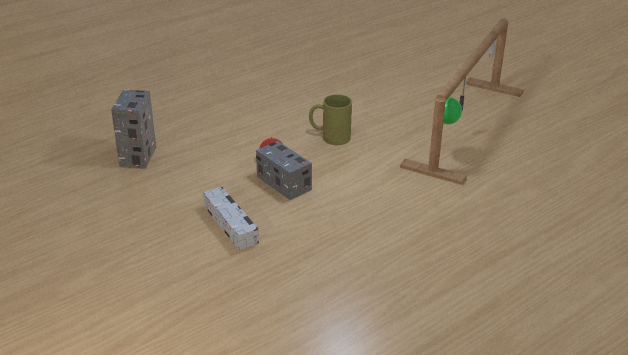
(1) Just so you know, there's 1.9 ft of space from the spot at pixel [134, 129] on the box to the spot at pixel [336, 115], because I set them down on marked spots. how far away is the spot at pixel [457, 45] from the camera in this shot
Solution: 10.1 ft
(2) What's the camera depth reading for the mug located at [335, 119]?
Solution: 8.1 ft
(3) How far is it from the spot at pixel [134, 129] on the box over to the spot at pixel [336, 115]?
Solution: 1.9 ft
